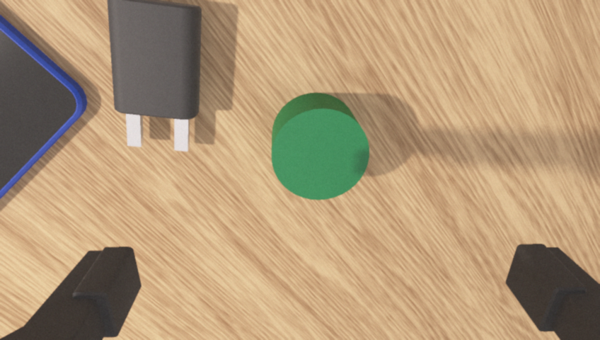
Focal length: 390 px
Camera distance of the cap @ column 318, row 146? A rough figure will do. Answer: ~17 cm
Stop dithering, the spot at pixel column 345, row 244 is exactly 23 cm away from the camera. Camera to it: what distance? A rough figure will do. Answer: 23 cm
